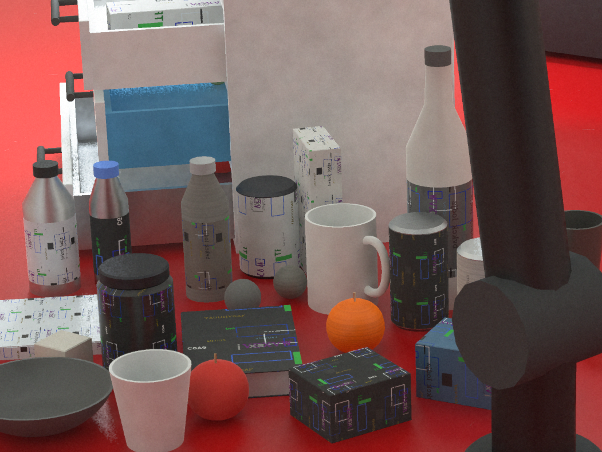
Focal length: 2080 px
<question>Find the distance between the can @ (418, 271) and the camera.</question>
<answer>231 centimeters</answer>
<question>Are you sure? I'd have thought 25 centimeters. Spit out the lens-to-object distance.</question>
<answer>231 centimeters</answer>
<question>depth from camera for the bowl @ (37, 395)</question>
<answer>219 centimeters</answer>
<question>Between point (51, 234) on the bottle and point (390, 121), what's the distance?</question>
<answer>44 centimeters</answer>
